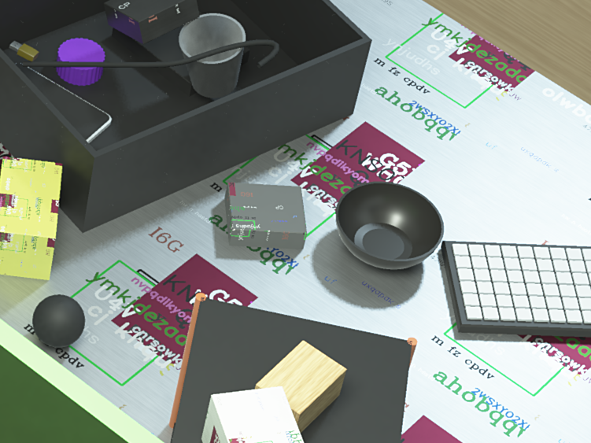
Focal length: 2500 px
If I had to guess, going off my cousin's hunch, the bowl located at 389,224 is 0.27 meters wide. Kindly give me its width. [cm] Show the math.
Depth ≈ 283.3 cm
Edges: (338, 200), (435, 248)
Size in the image = √((435 − 338)² + (248 − 200)²) = 108 px
True size = depth × size in the image ÷ focal length = 283.3 × 108 ÷ 2500 = 12.2 cm
